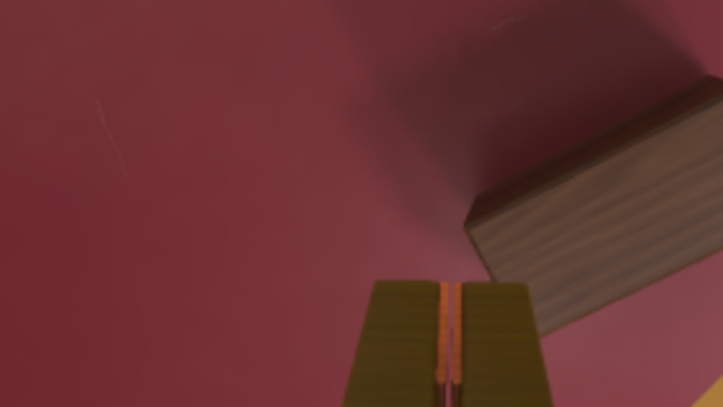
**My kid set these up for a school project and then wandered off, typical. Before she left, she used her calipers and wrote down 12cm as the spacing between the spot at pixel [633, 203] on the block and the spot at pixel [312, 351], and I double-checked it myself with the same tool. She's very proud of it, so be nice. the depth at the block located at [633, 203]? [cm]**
approx. 20.9 centimeters

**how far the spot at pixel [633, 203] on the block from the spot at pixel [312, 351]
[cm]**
12 centimeters

